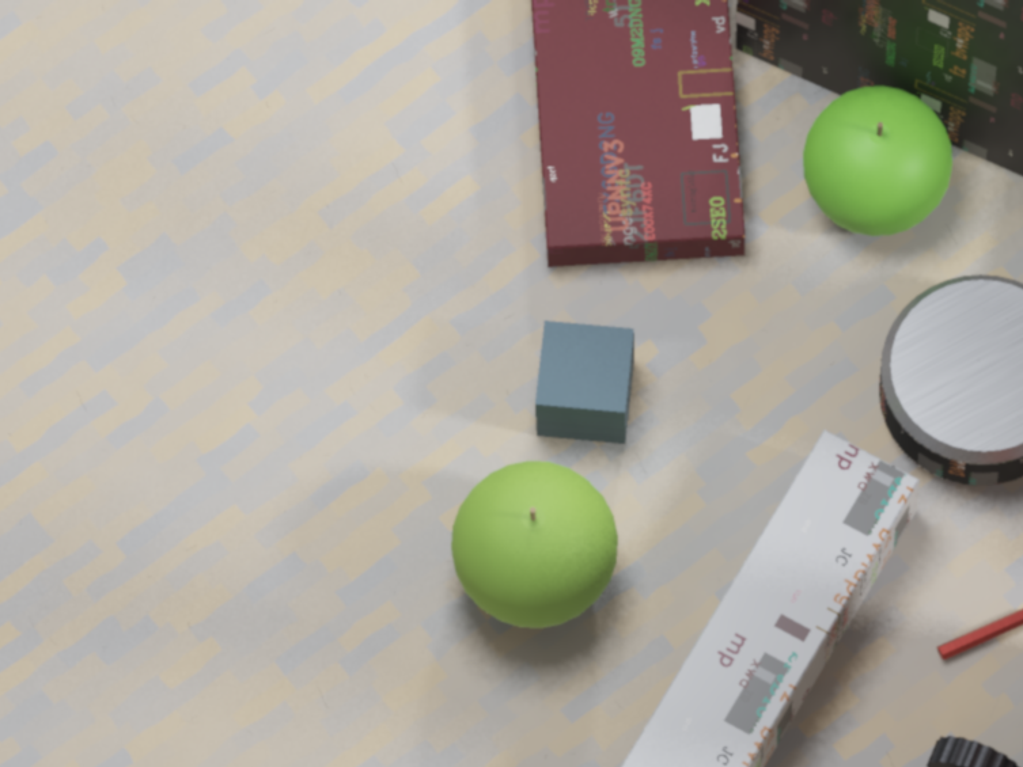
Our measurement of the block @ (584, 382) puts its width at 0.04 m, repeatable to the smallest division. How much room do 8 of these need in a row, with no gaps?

0.32 m.

